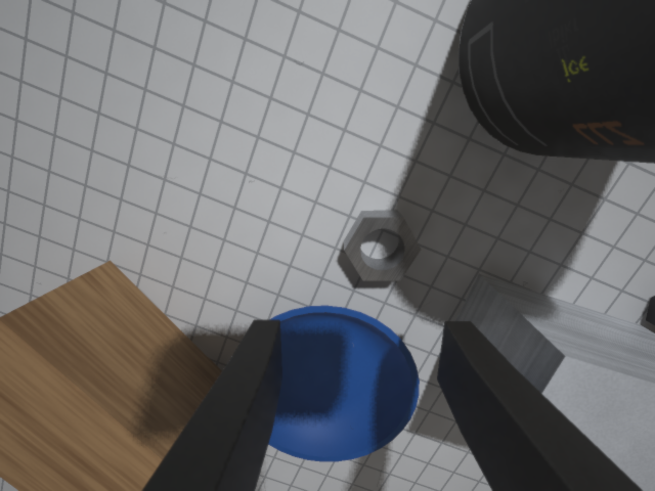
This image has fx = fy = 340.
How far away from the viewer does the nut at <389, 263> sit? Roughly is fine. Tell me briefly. It's 5 inches away.
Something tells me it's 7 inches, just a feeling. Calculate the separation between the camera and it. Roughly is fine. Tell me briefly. Its depth is about 5 inches.
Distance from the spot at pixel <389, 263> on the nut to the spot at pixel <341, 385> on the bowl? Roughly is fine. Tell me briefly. It's about 3 inches.
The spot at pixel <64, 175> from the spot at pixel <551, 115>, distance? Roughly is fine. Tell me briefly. Around 7 inches.
